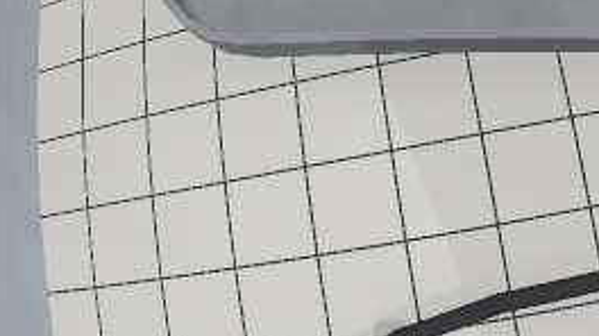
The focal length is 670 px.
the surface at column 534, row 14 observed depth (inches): 7.3
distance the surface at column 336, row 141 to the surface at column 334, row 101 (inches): 0.5
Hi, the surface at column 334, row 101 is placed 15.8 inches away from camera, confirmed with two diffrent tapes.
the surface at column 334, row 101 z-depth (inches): 15.8
